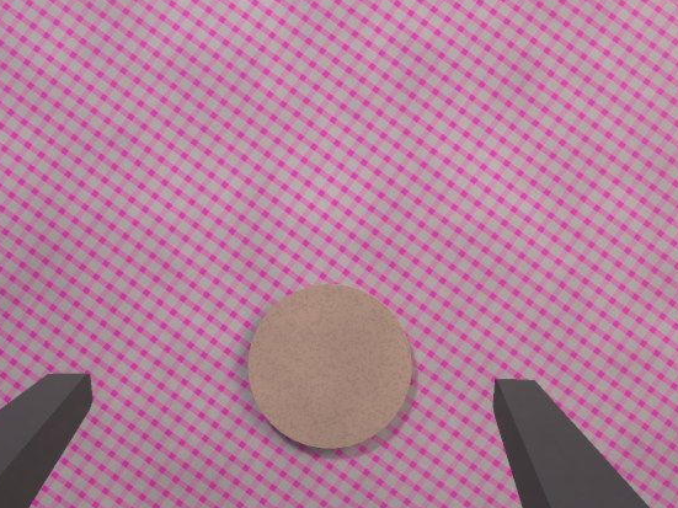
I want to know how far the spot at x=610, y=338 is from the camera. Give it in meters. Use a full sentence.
Seen from the camera, the spot at x=610, y=338 lies at a depth of 0.394m.
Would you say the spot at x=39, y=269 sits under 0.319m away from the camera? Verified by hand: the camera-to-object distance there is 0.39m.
No
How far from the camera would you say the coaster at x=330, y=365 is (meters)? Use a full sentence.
The coaster at x=330, y=365 has a depth from the camera of 0.382m.
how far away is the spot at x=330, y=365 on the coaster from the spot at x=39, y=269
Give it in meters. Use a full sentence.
Measured in 3D, the distance from the spot at x=330, y=365 on the coaster to the spot at x=39, y=269 is 0.163m.
